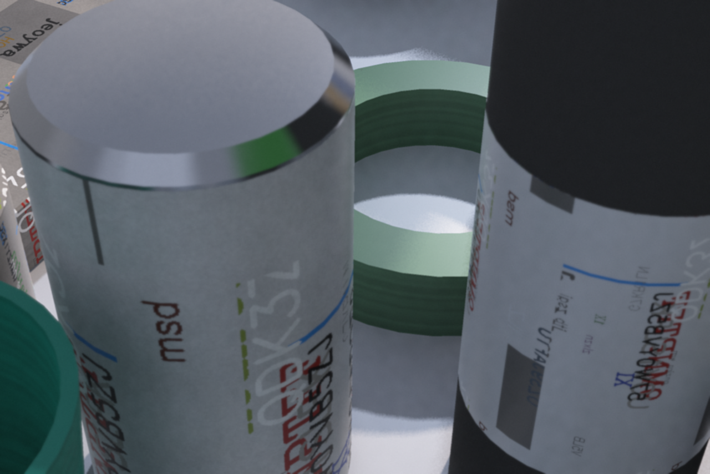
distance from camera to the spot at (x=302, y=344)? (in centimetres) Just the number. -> 22.8
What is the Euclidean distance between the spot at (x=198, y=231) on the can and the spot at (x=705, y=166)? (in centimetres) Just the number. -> 8.7
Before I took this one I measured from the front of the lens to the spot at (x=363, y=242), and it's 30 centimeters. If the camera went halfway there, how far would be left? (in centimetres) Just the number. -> 15
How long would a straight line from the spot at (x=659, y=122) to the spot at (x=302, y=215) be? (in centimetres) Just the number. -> 6.2
